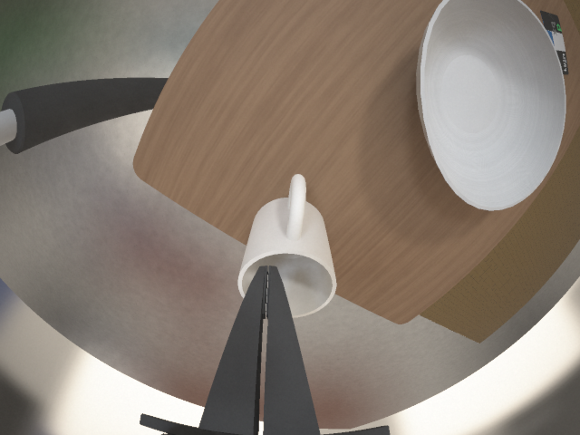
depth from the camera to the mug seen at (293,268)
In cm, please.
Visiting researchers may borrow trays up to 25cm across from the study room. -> The camera is 23.7cm from the mug seen at (293,268).
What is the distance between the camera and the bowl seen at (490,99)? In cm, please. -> It's 15.8cm away.
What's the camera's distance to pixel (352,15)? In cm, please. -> I'd estimate 14cm.
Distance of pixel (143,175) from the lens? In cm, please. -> I'd say 20.9cm.
